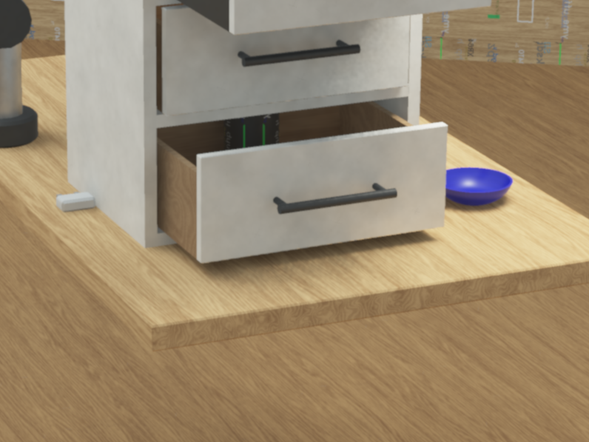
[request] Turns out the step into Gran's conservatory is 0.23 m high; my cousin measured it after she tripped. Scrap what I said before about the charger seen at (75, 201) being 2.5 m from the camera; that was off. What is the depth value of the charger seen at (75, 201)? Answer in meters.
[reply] 2.95
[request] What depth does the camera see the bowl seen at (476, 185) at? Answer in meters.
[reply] 3.03
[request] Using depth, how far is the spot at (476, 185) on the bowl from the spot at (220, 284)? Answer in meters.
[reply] 0.44
